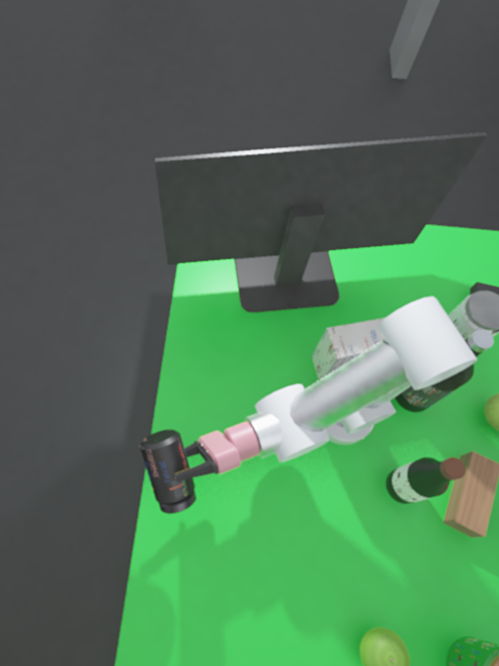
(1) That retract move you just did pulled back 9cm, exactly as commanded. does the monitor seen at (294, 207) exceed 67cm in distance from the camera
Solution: Yes.
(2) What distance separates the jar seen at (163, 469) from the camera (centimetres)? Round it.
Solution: 81cm.
